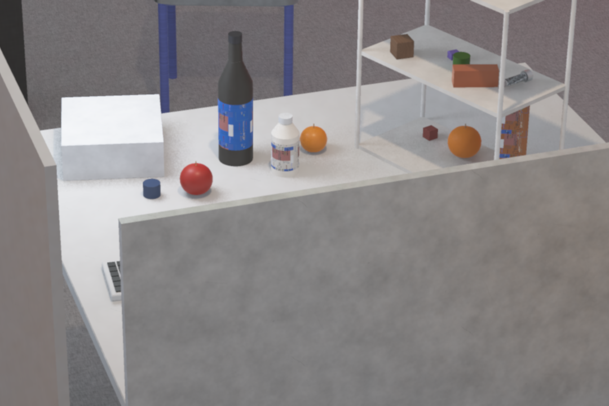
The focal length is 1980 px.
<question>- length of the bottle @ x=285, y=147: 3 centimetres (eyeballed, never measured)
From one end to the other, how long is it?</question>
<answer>14 centimetres.</answer>
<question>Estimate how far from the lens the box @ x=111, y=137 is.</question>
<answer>425 centimetres.</answer>
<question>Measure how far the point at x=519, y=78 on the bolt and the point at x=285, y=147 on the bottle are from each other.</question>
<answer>52 centimetres.</answer>
